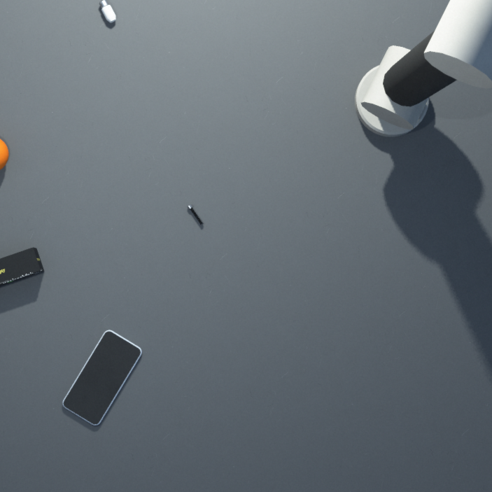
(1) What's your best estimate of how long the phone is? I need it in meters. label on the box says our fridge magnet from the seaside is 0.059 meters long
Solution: around 0.16 meters
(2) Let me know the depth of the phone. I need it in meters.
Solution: around 2.13 meters
